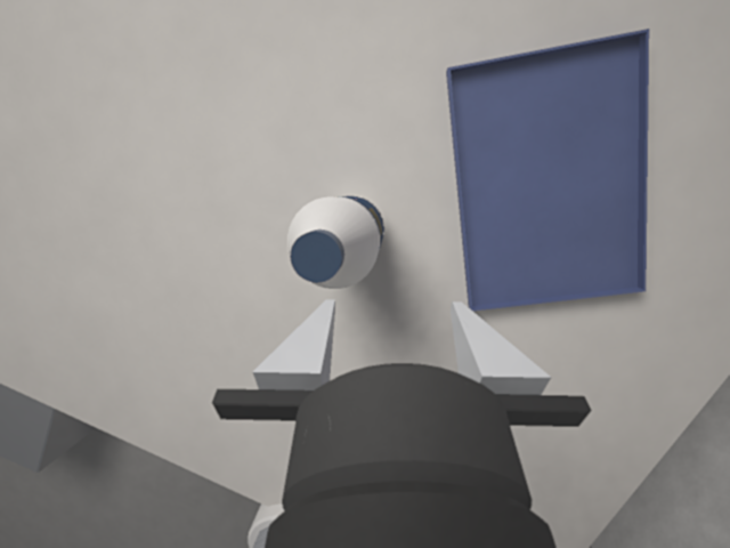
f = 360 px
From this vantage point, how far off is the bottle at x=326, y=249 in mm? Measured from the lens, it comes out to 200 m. About 202 mm, going by the photo. Is 200 m a typo?
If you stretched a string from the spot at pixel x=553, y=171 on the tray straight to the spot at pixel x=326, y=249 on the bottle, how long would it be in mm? Estimated: 266 mm.
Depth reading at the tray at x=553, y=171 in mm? Looks like 347 mm.
